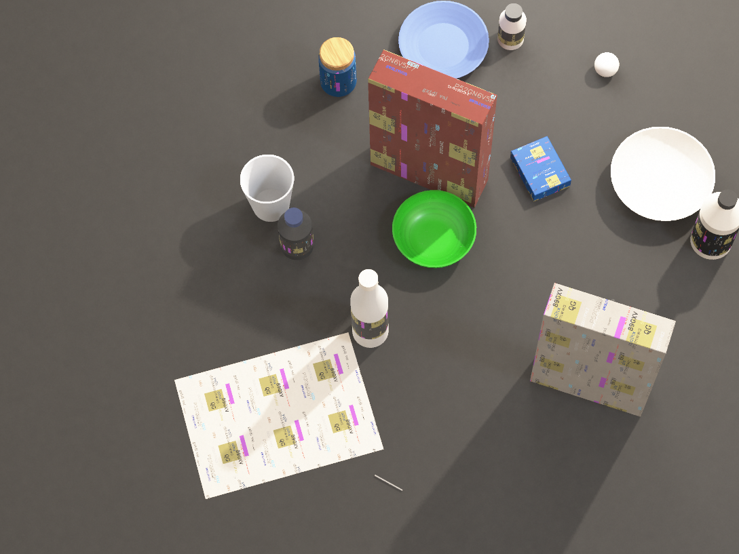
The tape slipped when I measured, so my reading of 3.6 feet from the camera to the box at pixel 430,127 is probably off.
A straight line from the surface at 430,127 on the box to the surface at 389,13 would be 1.4 feet long.
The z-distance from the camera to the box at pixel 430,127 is 9.6 feet.
